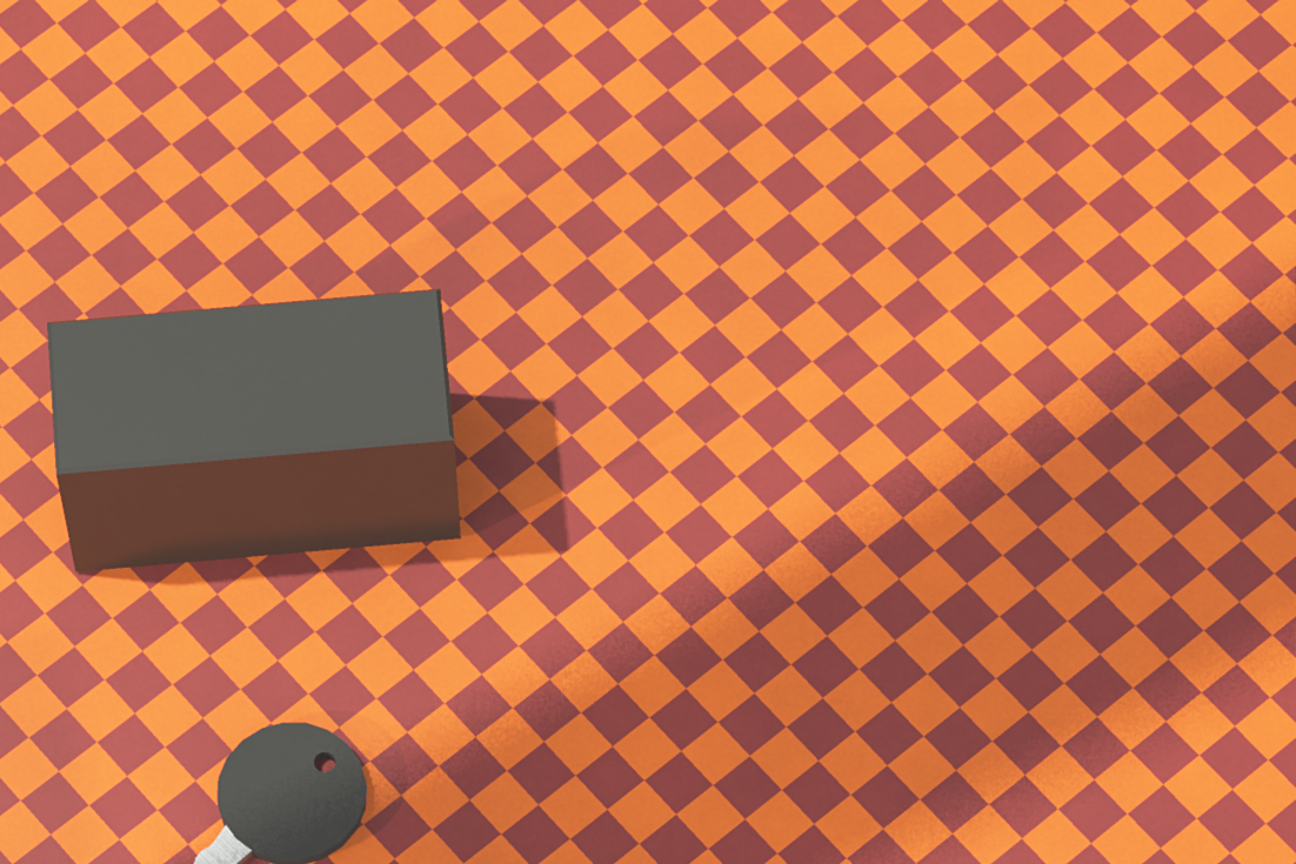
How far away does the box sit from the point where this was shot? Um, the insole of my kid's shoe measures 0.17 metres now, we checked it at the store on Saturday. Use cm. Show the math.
Real size ≈ 7.1 cm
Opposite edges: (54, 447), (450, 413)
Size in the image = √((450 − 54)² + (447 − 413)²) = 397 px
Focal length ≈ 6090 px
Distance = focal length × real size ÷ size in the image = 6090 × 7.1 ÷ 397 = 108.9 cm
